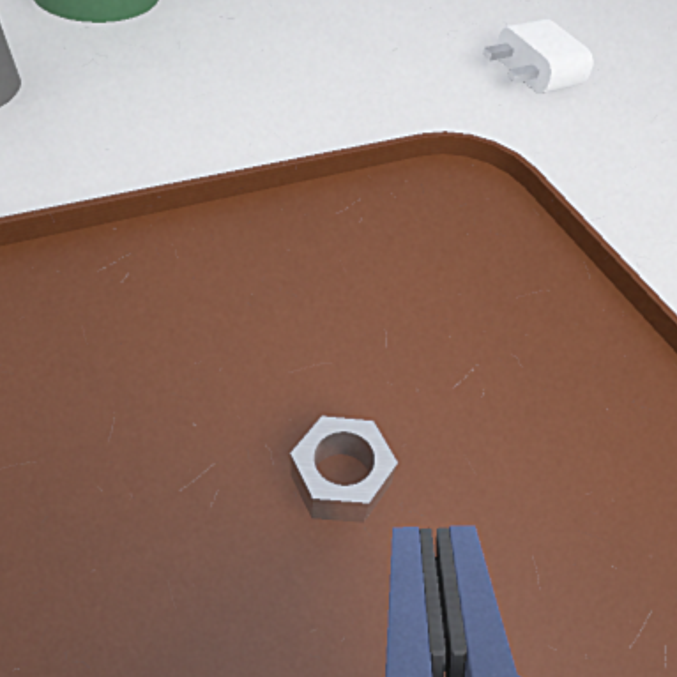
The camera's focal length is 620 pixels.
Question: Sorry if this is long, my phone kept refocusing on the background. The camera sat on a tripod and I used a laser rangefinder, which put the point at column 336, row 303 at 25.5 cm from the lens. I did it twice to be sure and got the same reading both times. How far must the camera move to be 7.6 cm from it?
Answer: 17.9 cm

